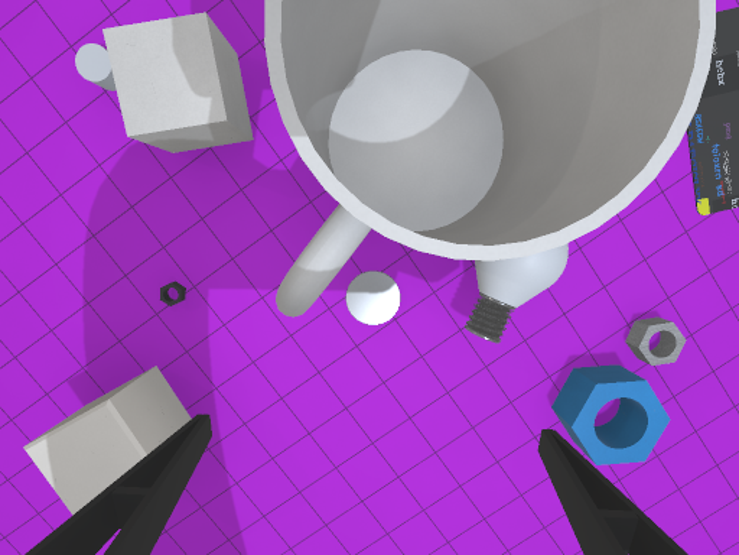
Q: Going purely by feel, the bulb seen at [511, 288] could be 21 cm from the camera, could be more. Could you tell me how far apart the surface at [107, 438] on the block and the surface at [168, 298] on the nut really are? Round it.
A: 6 cm
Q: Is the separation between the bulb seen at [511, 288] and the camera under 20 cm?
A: Yes
